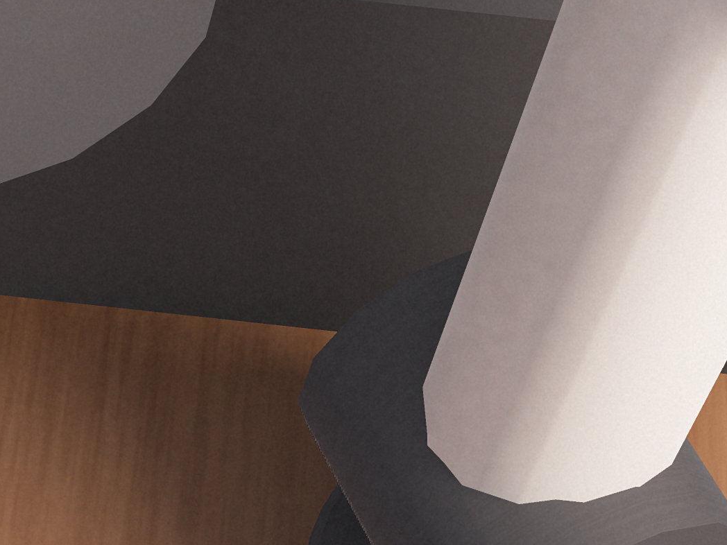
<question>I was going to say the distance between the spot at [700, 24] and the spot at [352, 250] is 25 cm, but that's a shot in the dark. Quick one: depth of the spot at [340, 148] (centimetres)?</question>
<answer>76.7</answer>
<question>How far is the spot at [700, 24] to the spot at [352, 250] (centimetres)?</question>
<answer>31.6</answer>
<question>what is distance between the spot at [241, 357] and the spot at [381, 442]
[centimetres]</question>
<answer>17.4</answer>
